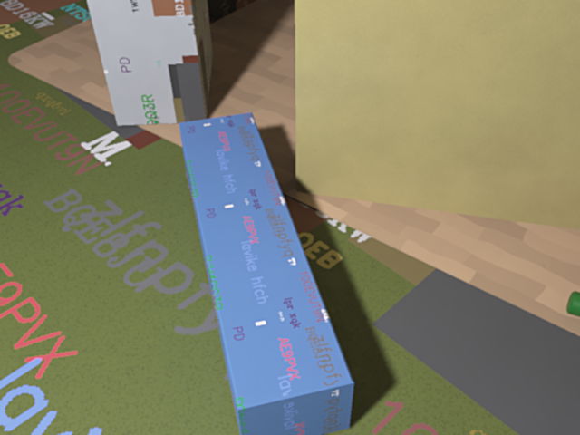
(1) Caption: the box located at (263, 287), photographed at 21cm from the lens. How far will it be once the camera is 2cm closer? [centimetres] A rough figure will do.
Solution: 19
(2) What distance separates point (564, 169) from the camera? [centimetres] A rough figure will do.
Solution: 25
